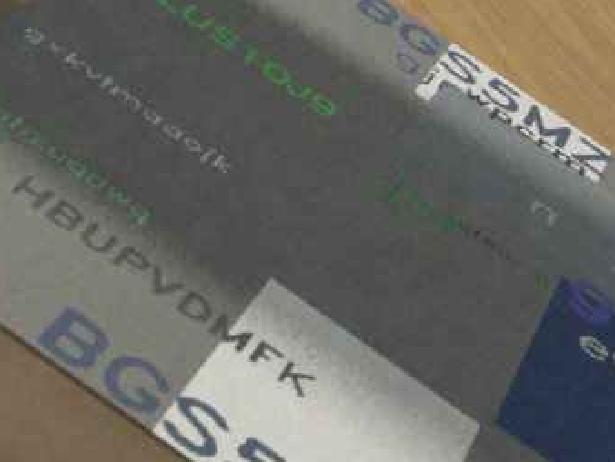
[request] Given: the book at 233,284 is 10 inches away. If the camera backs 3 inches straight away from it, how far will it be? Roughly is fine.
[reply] 13 inches
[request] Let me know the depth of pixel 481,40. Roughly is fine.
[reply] approximately 16 inches
